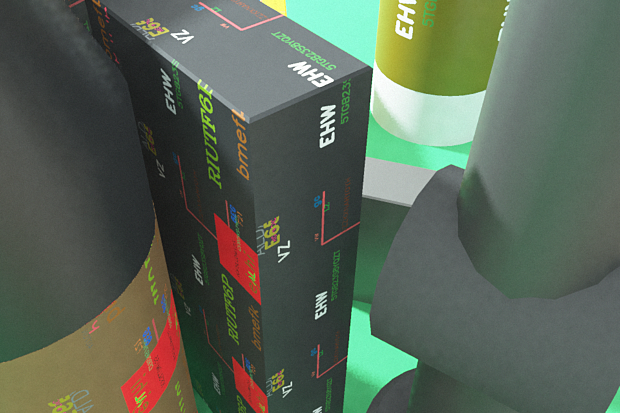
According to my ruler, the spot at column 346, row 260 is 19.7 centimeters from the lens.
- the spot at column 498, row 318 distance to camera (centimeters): 15.7
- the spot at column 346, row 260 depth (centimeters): 19.7
